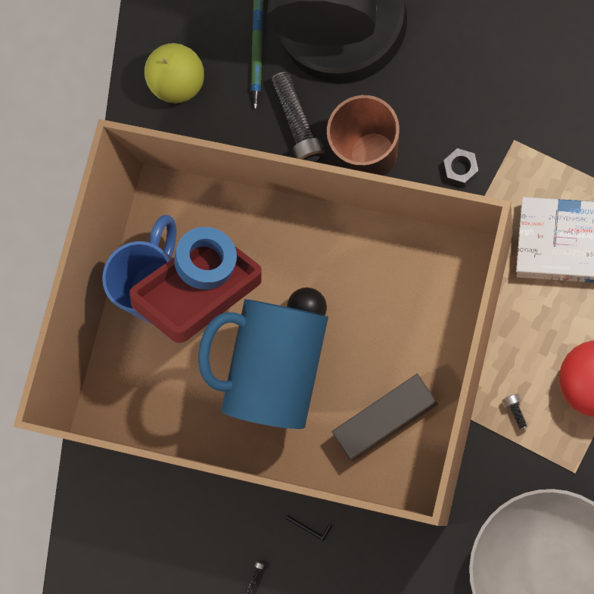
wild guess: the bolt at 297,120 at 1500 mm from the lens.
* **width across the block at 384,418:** 35 mm.
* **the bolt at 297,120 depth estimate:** 1210 mm.
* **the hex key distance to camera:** 1165 mm.
